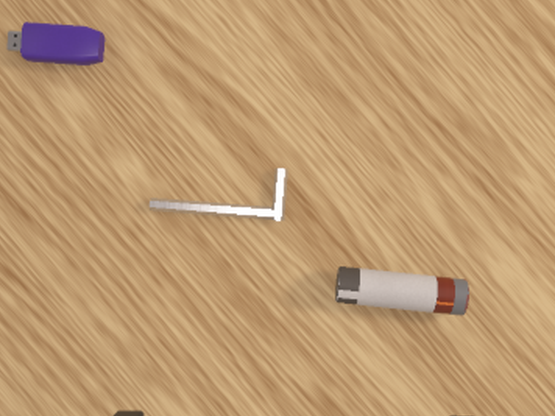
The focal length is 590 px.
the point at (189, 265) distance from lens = 9.4 inches
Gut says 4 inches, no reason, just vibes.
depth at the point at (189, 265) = 9.4 inches
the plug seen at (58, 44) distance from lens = 9.3 inches
